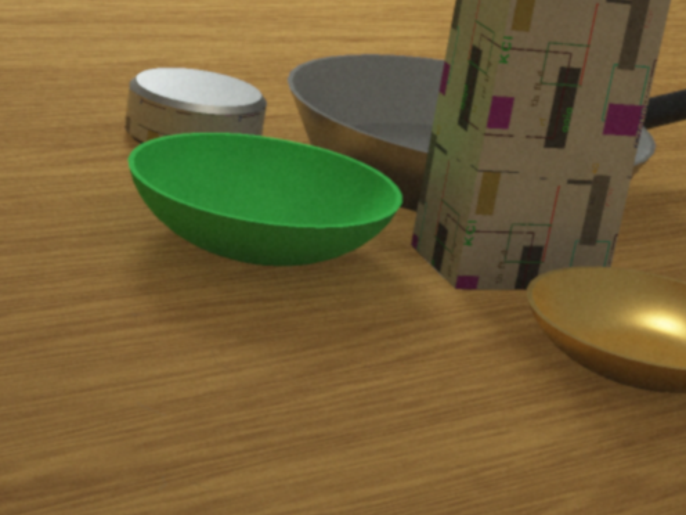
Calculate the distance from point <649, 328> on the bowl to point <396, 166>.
Approx. 19.6cm
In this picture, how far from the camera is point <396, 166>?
Approx. 100.3cm
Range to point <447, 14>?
Approx. 156.6cm
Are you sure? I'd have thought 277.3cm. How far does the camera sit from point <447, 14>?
Approx. 156.6cm
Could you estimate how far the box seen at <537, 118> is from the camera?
Approx. 88.8cm
